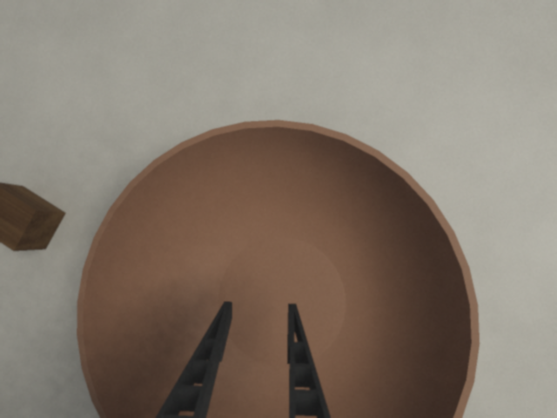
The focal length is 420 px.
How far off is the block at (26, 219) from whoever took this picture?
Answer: 22.6 centimeters
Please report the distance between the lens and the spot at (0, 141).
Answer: 25.9 centimeters
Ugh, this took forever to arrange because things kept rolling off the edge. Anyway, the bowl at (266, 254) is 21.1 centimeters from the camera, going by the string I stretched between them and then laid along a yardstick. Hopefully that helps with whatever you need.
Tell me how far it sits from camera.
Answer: 21.1 centimeters
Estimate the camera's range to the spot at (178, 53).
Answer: 22.8 centimeters
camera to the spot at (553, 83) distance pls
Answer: 20 centimeters
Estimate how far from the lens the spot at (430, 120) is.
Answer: 20.7 centimeters
